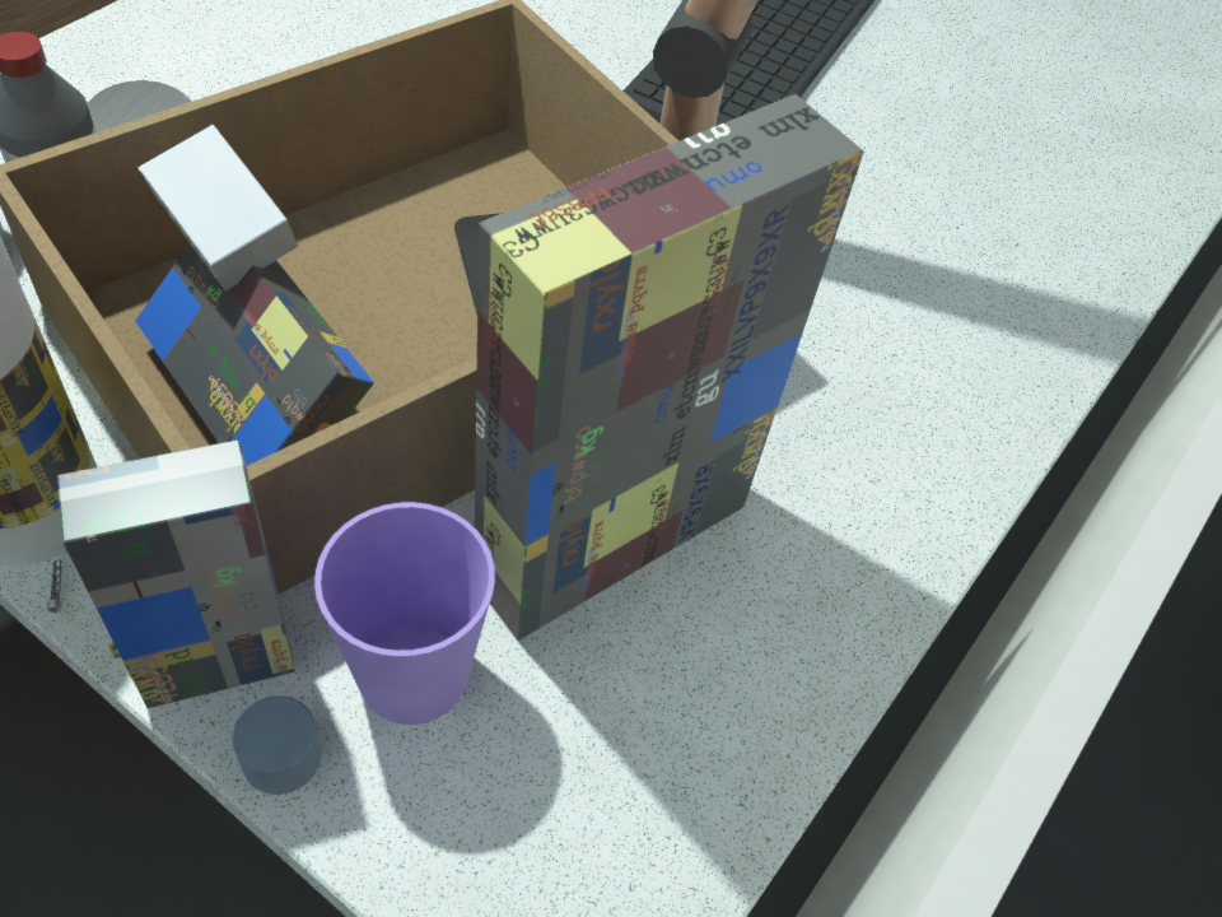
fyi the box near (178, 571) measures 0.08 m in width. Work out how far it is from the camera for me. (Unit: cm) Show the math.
Actual size ~ 8.0 cm, as given
Edge pixels: (89, 595), (266, 551)
Size in the image = sqrt((266 - 89)**2 + (595 - 551)**2) = 182 px
Focal length ~ 1180 px
Depth = focal length * actual size / size in the image = 1180 * 8.0 / 182 = 51.9 cm
